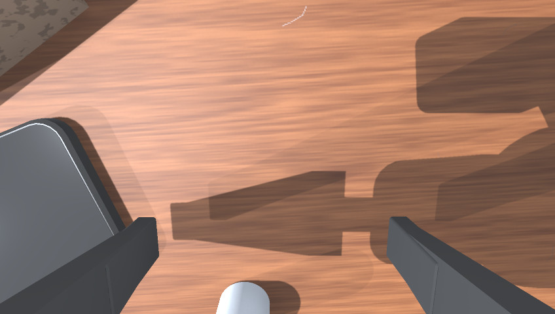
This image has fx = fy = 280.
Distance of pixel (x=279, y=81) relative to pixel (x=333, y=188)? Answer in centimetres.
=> 5
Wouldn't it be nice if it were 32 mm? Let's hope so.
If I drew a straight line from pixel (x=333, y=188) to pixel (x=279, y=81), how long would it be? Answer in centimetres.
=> 5
